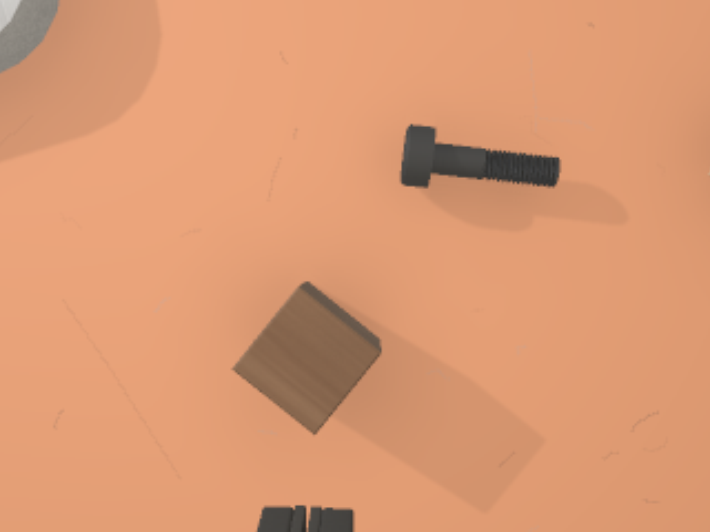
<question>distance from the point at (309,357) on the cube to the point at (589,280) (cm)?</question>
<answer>9.7</answer>
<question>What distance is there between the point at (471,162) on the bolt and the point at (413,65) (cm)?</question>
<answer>4</answer>
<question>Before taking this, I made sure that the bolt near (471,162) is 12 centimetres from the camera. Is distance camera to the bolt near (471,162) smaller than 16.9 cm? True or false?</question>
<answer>True.</answer>
